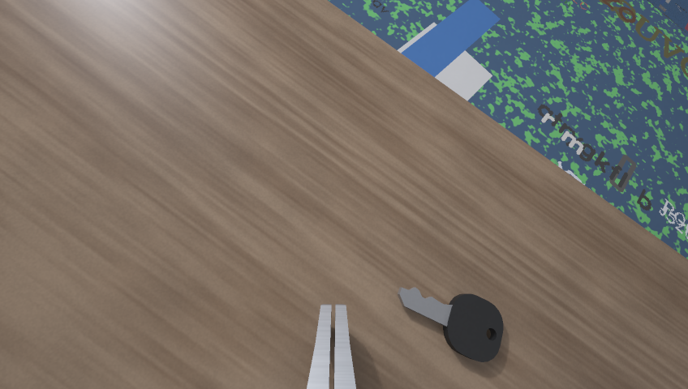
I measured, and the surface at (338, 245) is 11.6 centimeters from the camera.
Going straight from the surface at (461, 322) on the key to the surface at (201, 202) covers 10.5 centimeters.
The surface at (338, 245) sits 11.6 centimeters from the camera.
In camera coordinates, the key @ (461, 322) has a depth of 11.4 centimeters.
